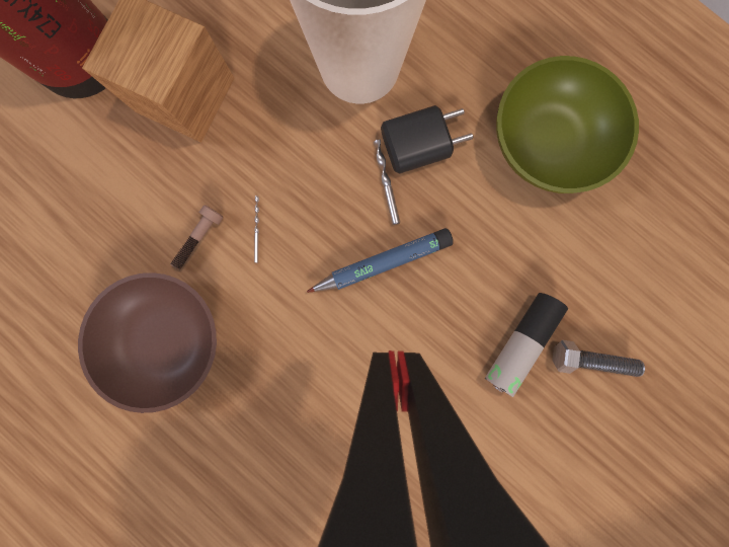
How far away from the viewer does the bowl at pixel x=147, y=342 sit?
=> 264 mm
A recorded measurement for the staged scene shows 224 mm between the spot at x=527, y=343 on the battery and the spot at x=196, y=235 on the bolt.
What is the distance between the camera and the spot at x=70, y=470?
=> 251 mm
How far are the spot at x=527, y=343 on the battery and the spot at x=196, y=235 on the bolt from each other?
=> 224 mm
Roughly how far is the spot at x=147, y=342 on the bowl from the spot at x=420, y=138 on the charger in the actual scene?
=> 226 mm
